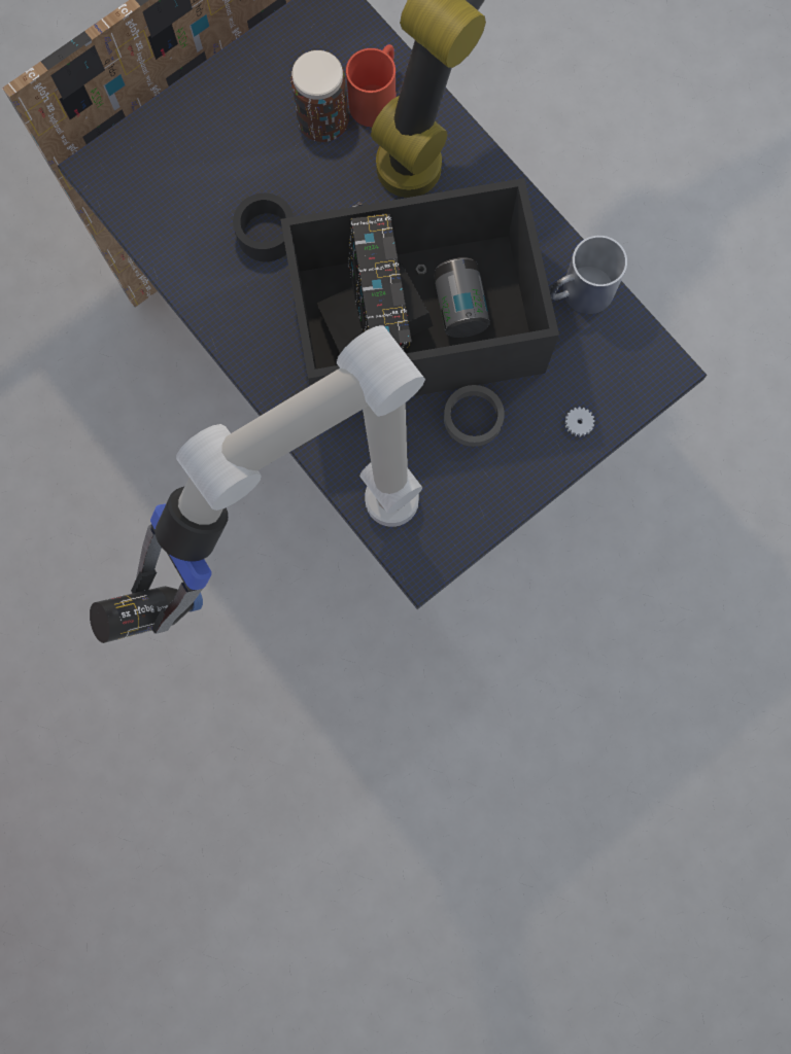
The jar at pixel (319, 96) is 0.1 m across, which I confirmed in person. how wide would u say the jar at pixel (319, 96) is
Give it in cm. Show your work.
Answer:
Real size = 10.0 cm (your figure)
So the width is 10.0 cm.
